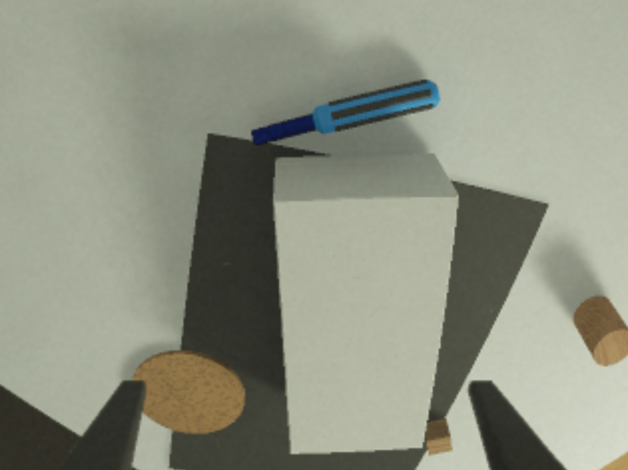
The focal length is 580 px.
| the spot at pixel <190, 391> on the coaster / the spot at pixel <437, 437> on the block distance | 202 millimeters |
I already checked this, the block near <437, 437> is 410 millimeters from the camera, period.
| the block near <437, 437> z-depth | 410 millimeters |
